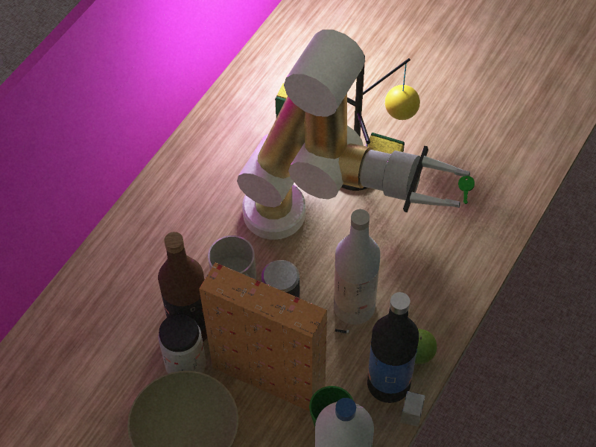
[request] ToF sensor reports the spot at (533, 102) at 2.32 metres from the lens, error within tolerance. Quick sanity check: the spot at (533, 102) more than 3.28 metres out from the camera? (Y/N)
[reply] N
